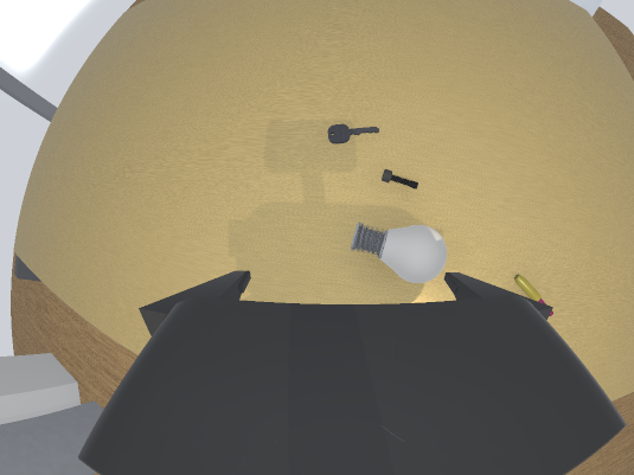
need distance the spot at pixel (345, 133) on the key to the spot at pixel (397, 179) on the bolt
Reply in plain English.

roughly 3 in

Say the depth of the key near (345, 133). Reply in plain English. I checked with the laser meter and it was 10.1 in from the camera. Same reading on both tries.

Depth: 10.1 in.

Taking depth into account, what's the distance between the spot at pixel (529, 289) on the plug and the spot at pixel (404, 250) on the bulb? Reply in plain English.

It comes to 5.8 in.

